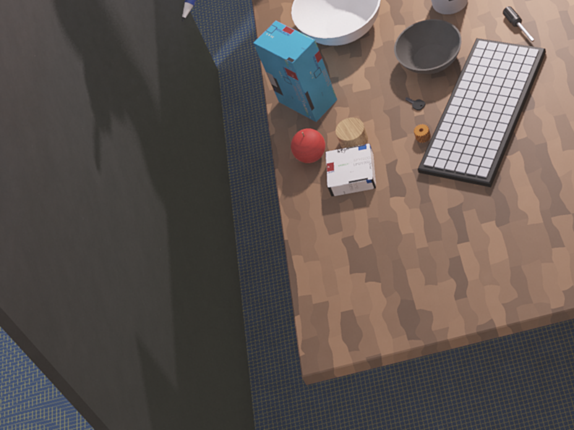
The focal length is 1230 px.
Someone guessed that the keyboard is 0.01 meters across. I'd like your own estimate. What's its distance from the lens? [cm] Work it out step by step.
Physical span ≈ 13.1 cm
Endpoints: (449, 97), (516, 124)
Span in pixels = √((516 − 449)² + (124 − 97)²) = 72 px
Distance = focal length × physical span ÷ span in pixels = 1230 × 13.1 ÷ 72 = 223.8 cm
